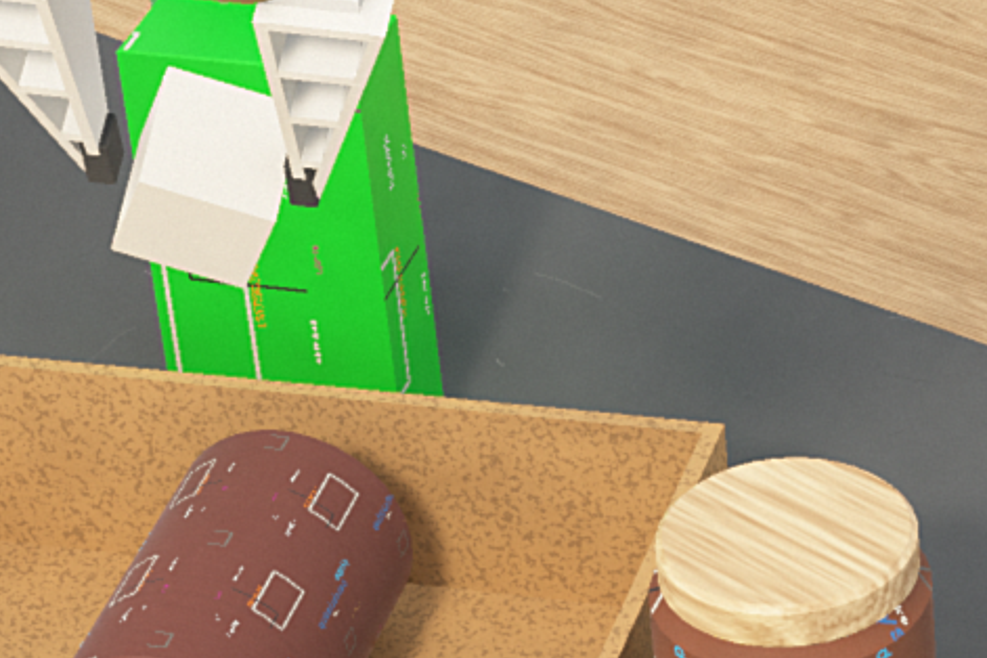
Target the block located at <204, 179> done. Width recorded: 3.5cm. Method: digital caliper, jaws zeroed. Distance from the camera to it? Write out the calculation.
True size ≈ 3.5 cm (as stated)
Opposite edges: (137, 157), (280, 198)
Apparent size = √((280 − 137)² + (198 − 157)²) = 149 px
Focal length ≈ 4600 px
Distance = focal length × true size / apparent size = 4600 × 3.5 / 149 = 108.1 cm
